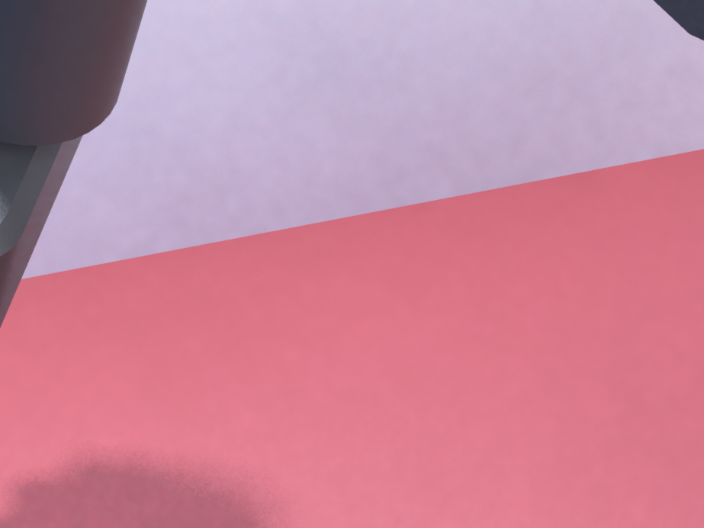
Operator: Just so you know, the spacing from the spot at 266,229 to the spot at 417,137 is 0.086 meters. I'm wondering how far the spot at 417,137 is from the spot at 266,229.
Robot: 0.086 meters
